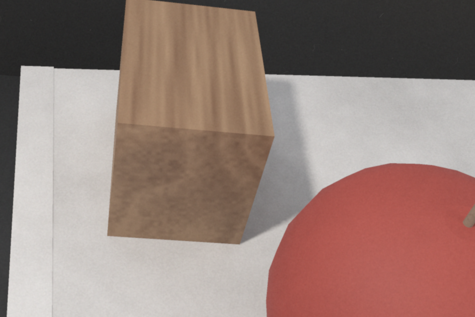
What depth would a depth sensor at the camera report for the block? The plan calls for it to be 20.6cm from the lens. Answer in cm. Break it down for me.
Actual size ≈ 4.9 cm
Endpoints: (115, 116), (273, 128)
Size in the image = √((273 - 115)² + (128 - 116)²) = 158 px
Focal length ≈ 690 px
Distance from the camera = focal length × actual size / size in the image = 690 × 4.9 / 158 = 21.4 cm
